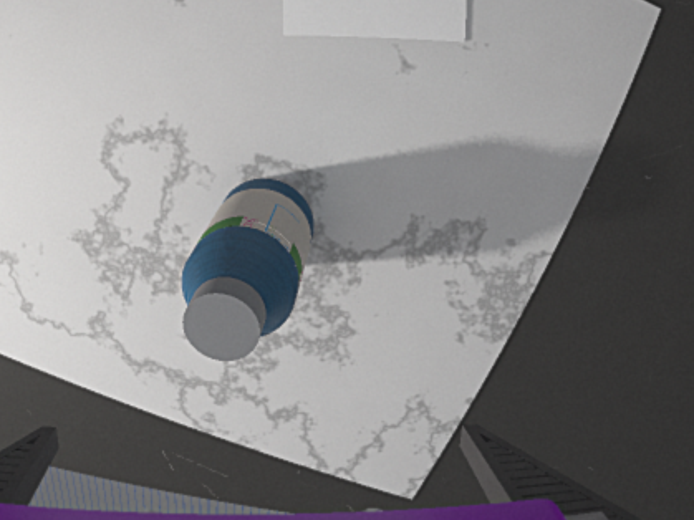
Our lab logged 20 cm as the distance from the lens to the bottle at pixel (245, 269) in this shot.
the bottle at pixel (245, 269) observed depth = 20 cm
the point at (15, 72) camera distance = 23.9 cm
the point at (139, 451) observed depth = 32.1 cm
